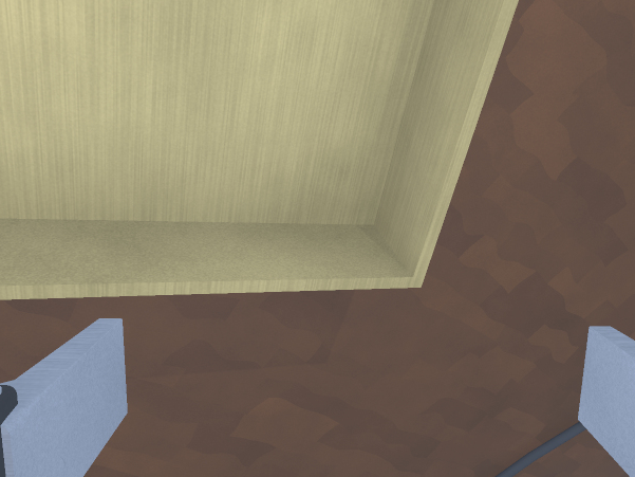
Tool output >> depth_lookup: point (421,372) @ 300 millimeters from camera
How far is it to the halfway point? That comes to 150 millimeters.
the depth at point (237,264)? The camera is 186 millimeters from point (237,264).
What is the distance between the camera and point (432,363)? The camera is 299 millimeters from point (432,363).
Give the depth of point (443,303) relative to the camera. It's 276 millimeters away.
